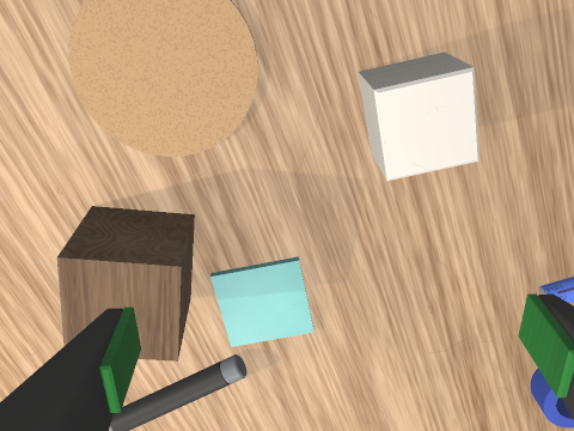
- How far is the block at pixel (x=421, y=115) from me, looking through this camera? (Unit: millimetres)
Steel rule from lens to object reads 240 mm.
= 240
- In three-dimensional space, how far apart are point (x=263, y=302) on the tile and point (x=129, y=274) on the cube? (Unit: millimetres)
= 99
